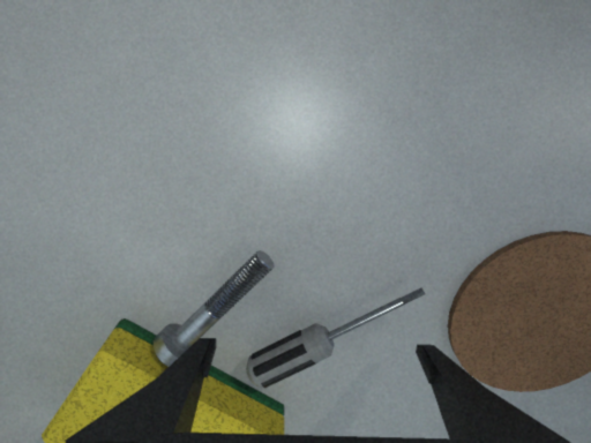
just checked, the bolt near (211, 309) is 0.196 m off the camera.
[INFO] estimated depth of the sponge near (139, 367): 0.195 m
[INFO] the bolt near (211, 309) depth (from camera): 0.196 m
